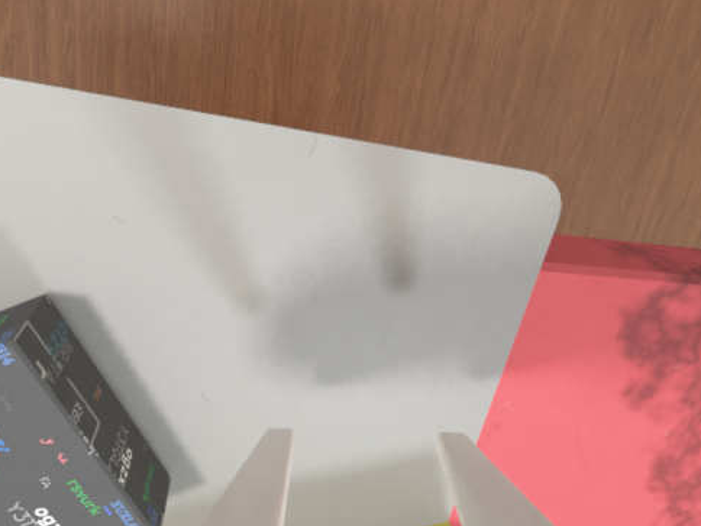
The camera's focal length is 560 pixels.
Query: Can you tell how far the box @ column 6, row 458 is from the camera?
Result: 128 mm
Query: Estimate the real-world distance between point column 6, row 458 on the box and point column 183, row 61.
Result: 923 mm
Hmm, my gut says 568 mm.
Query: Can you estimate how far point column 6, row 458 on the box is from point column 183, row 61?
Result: 923 mm
